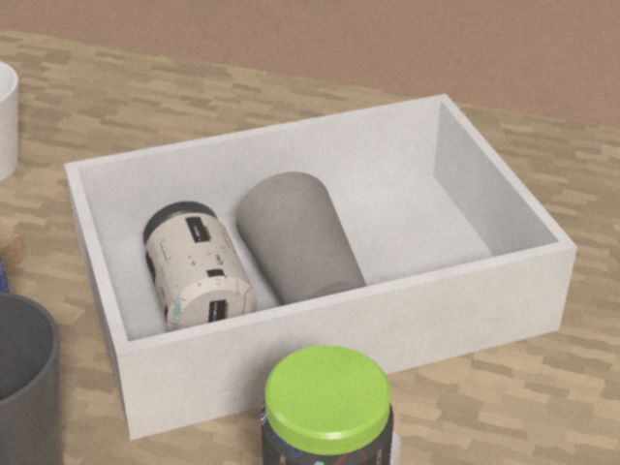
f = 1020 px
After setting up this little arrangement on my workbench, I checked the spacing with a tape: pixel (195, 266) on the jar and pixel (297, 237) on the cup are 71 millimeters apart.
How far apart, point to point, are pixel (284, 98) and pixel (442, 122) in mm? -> 192
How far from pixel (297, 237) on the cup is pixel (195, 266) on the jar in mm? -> 71
